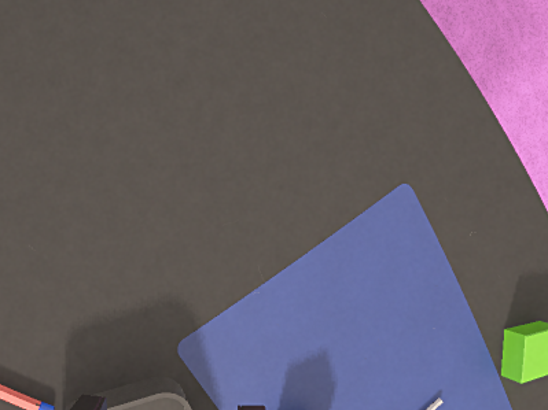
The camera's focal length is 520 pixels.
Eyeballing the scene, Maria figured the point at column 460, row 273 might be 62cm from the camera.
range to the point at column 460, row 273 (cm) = 47.4
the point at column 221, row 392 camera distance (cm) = 39.8
